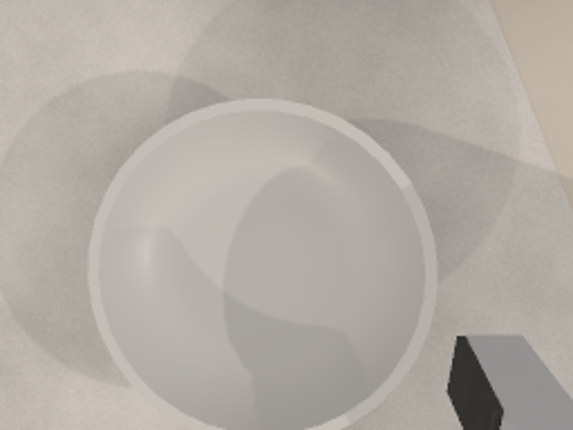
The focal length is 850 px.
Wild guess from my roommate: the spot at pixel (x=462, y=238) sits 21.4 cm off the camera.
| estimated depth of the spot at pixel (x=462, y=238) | 23.5 cm |
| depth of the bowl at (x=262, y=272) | 23.3 cm |
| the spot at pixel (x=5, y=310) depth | 24 cm |
